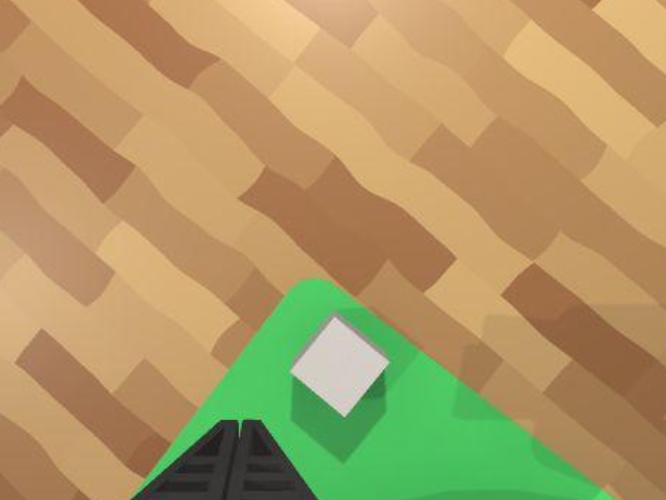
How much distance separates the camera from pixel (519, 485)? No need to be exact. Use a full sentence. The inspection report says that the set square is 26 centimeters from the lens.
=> The distance from the camera to pixel (519, 485) is 22 centimeters.
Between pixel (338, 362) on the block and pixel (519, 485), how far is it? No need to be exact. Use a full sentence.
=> In the real scene, pixel (338, 362) on the block and pixel (519, 485) are separated by 8 centimeters, point to point.
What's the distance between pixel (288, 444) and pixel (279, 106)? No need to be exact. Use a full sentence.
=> The 3D distance between pixel (288, 444) and pixel (279, 106) comes to 11 centimeters.
